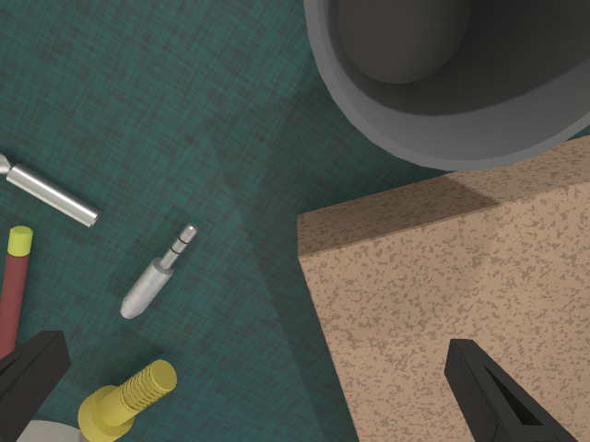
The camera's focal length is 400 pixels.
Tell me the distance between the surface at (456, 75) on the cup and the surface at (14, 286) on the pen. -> About 242 millimeters.
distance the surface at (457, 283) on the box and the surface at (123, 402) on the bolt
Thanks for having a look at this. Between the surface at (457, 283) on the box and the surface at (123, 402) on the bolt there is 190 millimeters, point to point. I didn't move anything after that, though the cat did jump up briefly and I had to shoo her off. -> 190 millimeters.
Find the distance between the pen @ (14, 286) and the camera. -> About 211 millimeters.
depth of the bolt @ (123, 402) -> About 224 millimeters.
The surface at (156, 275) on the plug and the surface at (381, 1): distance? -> About 164 millimeters.
